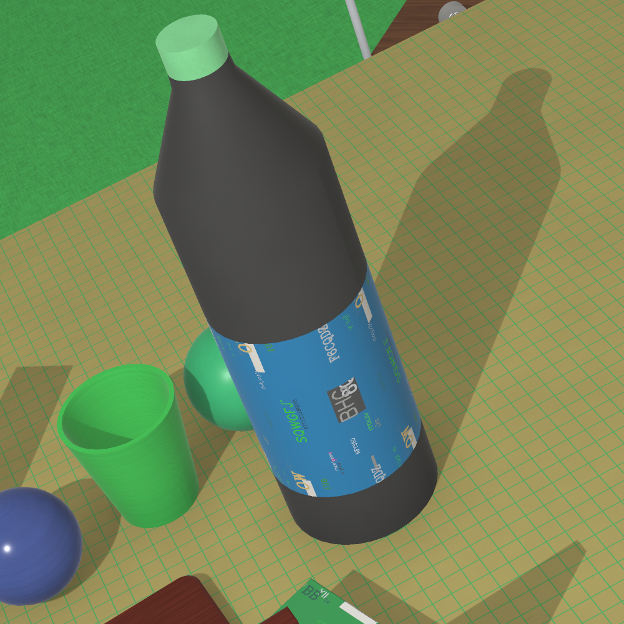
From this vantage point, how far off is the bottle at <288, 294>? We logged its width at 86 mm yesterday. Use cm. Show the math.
Physical size ≈ 8.6 cm, as given
Opposite edges: (200, 306), (362, 250)
Size in the image = √((362 - 200)² + (306 - 250)²) = 171 px
Focal length ≈ 1740 px
Distance from the camera = focal length × physical size / size in the image = 1740 × 8.6 / 171 = 87.5 cm
